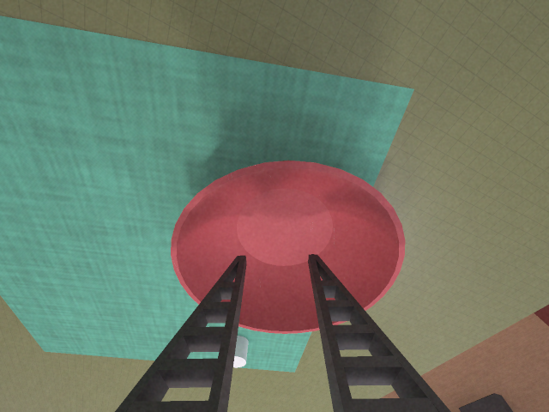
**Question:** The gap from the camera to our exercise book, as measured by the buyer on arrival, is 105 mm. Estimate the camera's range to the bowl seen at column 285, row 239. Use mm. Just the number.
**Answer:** 155

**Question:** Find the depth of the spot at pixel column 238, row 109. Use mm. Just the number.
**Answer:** 115

